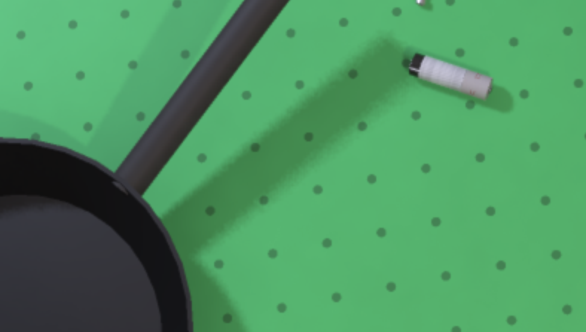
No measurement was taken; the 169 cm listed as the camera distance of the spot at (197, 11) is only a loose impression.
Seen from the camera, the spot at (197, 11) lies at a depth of 137 cm.
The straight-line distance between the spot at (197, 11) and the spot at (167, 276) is 17 cm.
